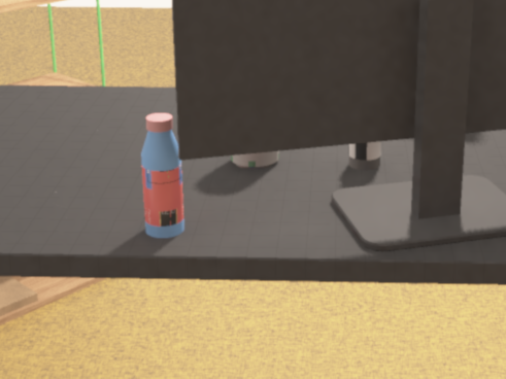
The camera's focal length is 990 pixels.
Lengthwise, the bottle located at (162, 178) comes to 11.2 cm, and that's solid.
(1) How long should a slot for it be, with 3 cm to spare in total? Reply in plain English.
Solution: It works out to 14.2 cm.
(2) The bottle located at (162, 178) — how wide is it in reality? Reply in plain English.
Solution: 3.3 cm wide.
